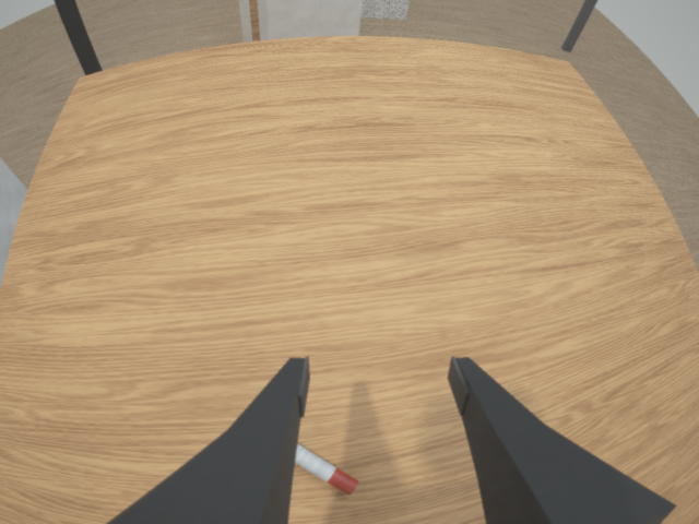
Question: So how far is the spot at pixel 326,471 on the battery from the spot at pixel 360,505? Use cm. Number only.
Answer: 3.3

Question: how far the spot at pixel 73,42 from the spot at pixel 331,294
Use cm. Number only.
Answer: 176.6

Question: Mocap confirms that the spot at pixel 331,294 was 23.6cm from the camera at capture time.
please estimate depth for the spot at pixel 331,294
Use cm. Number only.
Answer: 23.6

